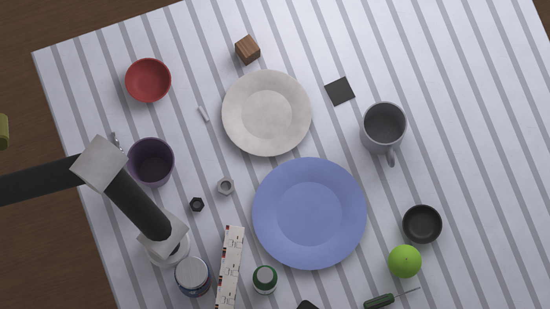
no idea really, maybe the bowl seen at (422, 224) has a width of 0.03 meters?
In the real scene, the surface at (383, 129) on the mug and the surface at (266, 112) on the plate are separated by 0.23 meters, point to point.
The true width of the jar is 0.06 meters.
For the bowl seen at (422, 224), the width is 0.08 meters.
